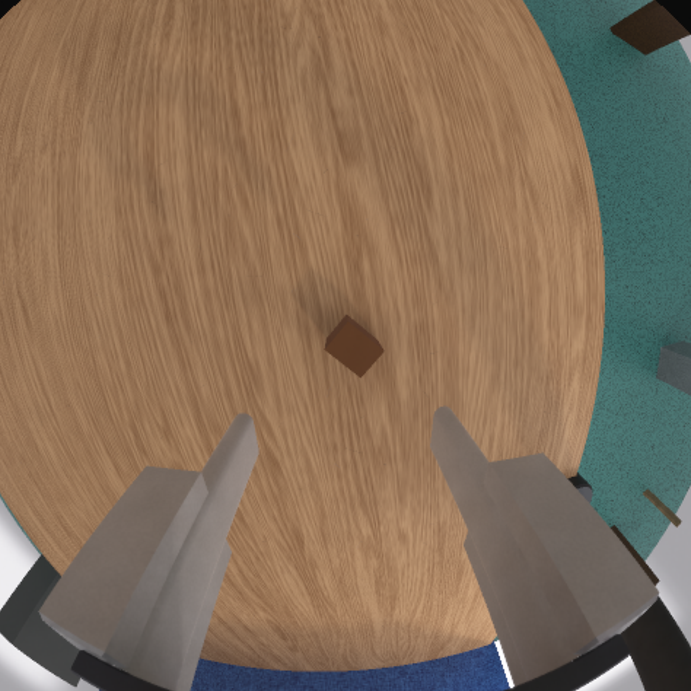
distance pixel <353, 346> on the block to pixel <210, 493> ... 5.4 inches
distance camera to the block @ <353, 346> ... 7.6 inches
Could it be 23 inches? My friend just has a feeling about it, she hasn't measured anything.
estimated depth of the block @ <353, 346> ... 7.6 inches
